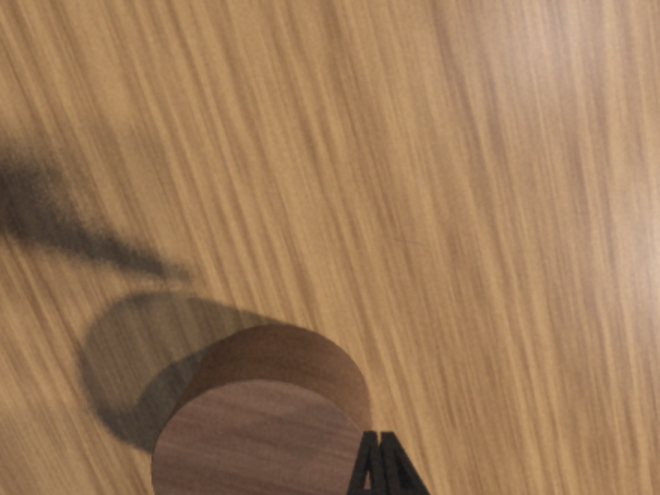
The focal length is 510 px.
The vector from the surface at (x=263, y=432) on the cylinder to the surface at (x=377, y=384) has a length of 0.043 meters.
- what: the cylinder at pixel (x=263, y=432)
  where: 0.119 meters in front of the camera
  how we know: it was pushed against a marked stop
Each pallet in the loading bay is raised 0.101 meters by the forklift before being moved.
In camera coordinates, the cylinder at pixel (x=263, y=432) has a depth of 0.119 meters.
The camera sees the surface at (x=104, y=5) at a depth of 0.126 meters.
